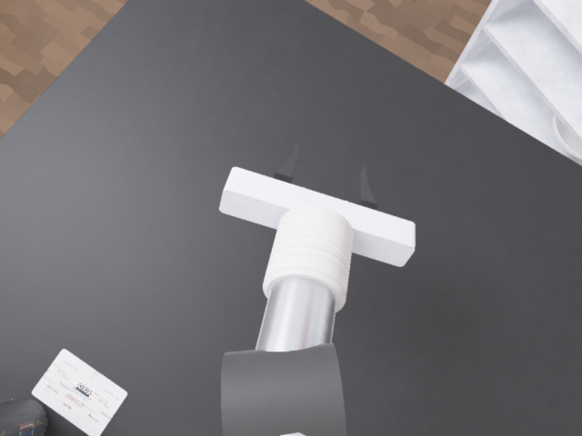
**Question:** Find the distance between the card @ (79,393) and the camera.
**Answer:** 52.3 cm

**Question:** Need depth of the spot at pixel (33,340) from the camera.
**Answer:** 53.8 cm

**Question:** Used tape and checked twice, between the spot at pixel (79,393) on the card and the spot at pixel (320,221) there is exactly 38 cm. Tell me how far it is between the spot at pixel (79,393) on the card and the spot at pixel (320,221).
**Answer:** 38 cm

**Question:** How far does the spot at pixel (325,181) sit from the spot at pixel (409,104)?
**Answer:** 15.5 cm

